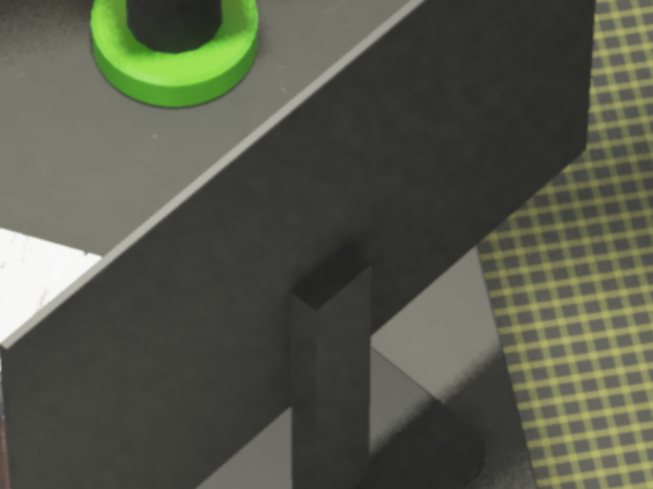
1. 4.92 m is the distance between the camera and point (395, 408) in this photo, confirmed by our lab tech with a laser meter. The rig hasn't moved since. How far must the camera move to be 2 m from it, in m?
2.92 m
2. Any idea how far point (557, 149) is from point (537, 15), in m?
0.23 m
